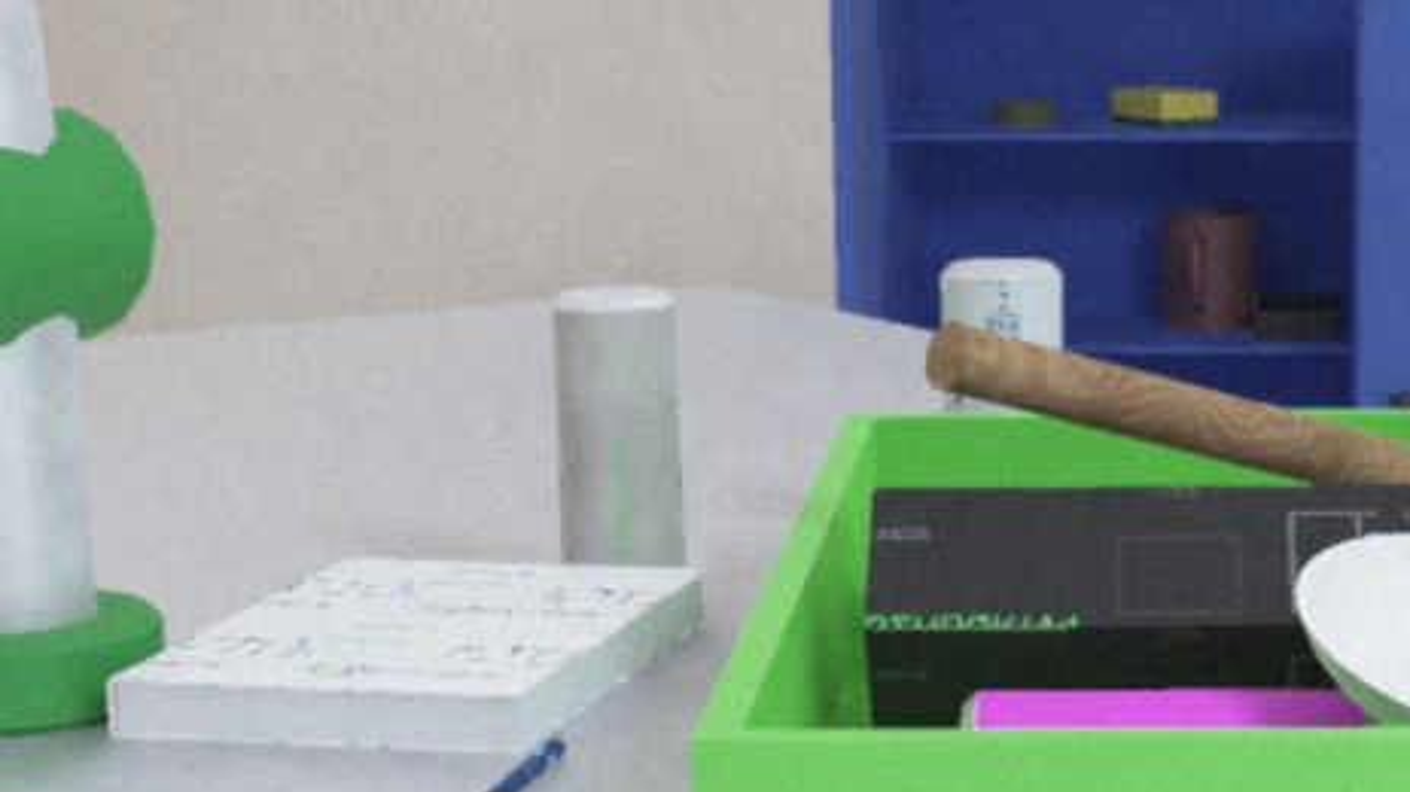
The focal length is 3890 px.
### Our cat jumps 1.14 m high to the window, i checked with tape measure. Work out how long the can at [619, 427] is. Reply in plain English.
The longest visible dimension of the can at [619, 427] is 0.12 m.

